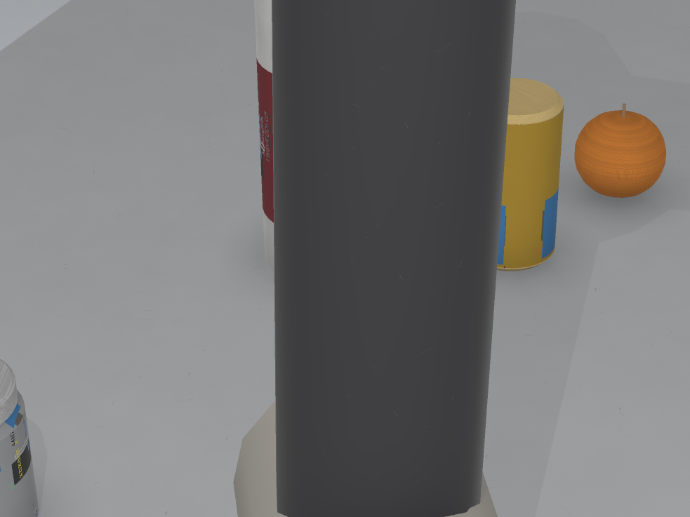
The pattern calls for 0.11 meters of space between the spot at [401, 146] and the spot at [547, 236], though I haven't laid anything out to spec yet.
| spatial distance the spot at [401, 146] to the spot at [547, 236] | 0.656 meters |
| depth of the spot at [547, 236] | 1.173 meters |
